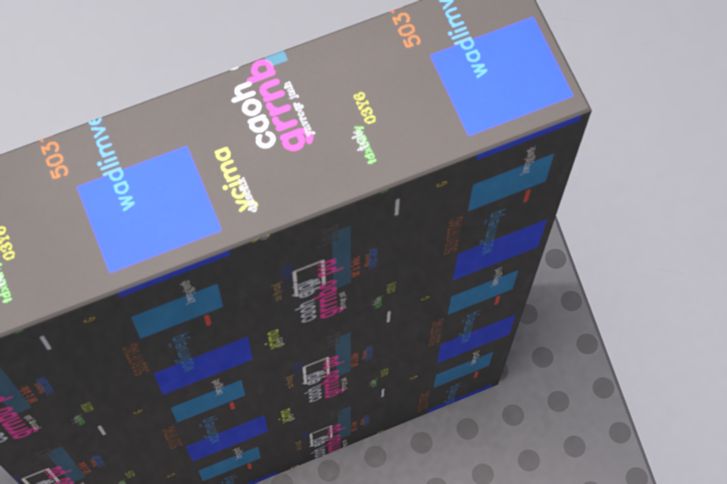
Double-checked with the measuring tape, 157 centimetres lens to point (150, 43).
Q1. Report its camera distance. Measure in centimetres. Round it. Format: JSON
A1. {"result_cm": 157}

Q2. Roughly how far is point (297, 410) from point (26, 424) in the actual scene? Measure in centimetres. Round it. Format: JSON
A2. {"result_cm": 14}

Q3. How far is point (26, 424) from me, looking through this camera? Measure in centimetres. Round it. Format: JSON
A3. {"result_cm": 49}

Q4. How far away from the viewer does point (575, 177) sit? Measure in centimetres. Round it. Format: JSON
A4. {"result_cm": 152}

